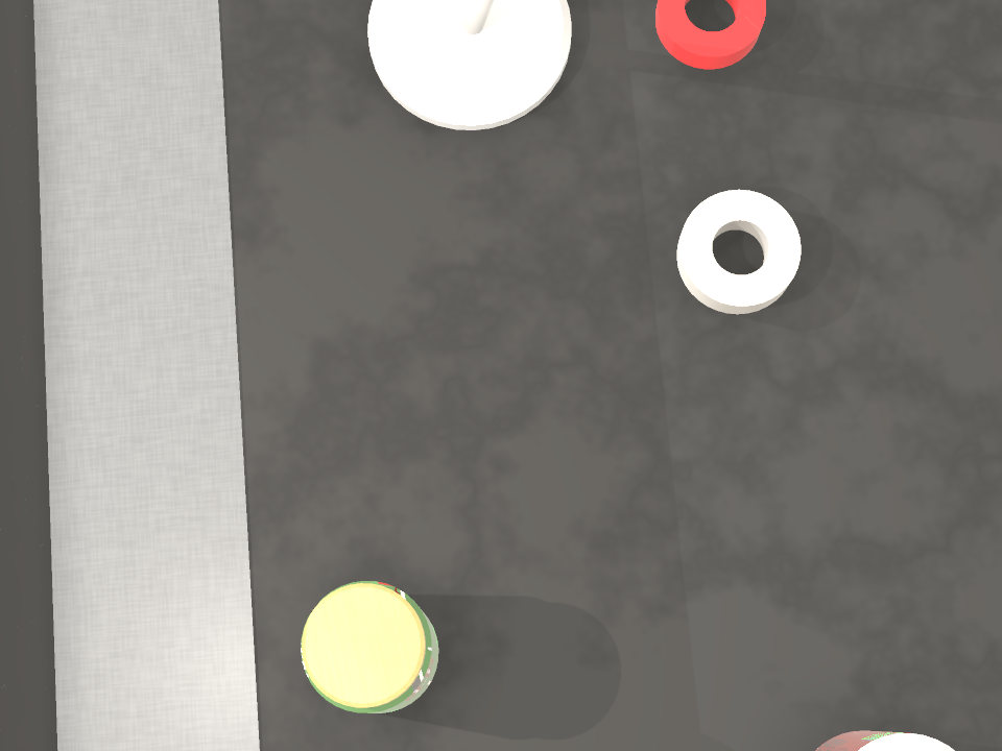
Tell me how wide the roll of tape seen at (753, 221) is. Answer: roughly 67 mm
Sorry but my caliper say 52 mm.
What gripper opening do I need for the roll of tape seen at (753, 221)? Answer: 52 mm
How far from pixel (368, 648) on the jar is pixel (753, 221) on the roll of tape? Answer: roughly 256 mm
